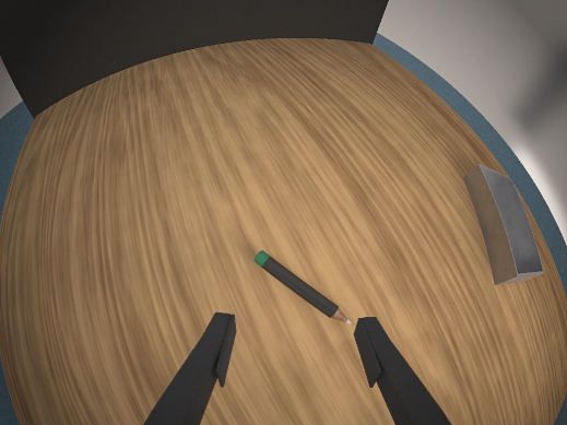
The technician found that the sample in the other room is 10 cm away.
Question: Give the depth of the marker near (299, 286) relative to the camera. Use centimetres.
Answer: 19.4 cm

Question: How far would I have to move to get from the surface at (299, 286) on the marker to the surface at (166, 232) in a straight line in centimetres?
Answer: 14.3 cm

